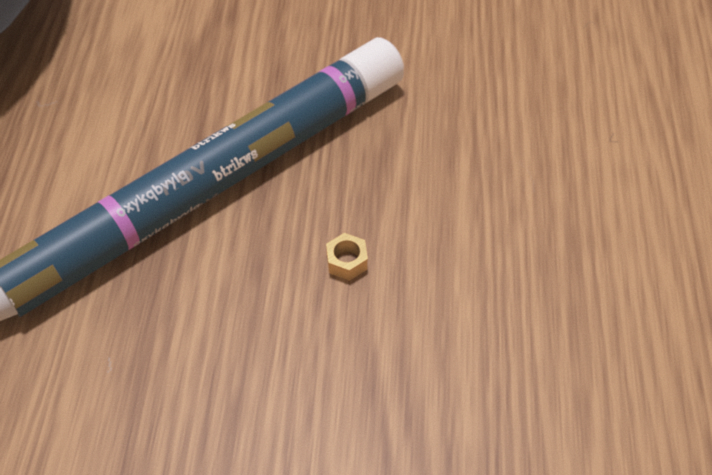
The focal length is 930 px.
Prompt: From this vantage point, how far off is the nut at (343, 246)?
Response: 23.1 cm

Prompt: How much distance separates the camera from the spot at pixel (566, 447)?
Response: 20.4 cm

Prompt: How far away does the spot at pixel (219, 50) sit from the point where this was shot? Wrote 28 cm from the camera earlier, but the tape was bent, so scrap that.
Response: 27.5 cm

